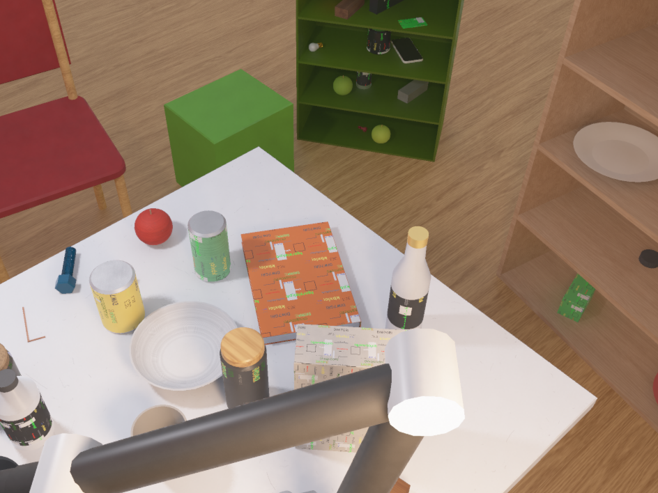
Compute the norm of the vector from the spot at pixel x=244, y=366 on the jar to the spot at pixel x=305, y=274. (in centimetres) 31.3 centimetres.
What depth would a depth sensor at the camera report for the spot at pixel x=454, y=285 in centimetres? 233.5 centimetres.
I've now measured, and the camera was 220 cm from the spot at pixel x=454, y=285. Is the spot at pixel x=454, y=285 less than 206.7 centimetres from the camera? Nope.
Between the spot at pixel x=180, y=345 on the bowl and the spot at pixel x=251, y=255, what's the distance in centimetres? 20.6 centimetres.
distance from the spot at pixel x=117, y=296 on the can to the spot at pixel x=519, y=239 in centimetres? 136.1 centimetres.
